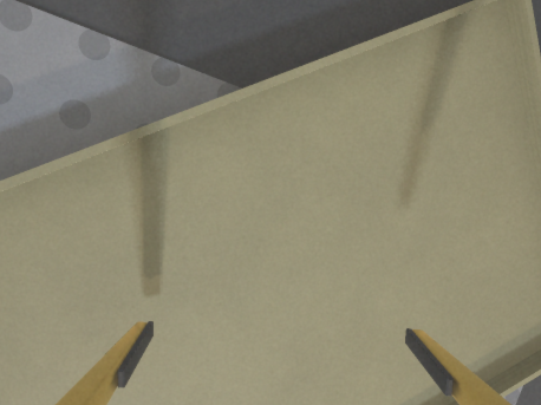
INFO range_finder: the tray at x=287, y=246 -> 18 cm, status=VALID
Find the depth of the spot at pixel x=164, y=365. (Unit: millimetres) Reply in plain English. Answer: 173mm from the camera.
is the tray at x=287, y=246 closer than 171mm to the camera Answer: No.
